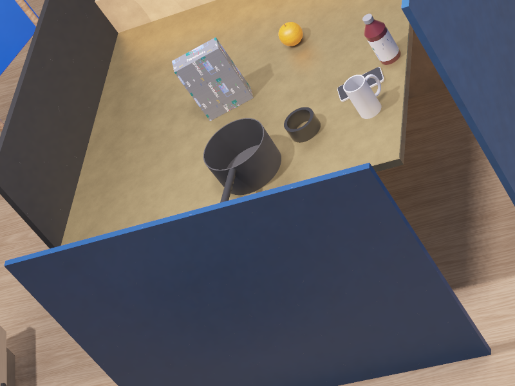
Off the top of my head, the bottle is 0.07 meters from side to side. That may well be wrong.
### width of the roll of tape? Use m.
0.09 meters

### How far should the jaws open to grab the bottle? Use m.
0.06 meters

